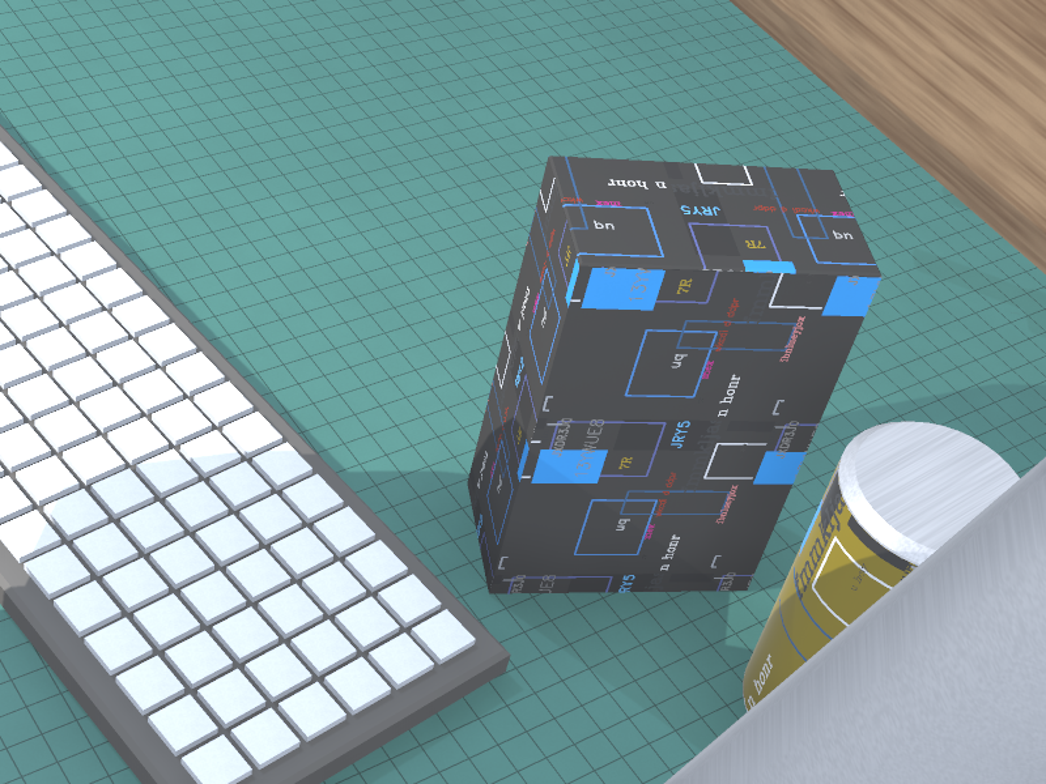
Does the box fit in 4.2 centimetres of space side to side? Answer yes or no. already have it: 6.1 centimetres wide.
no
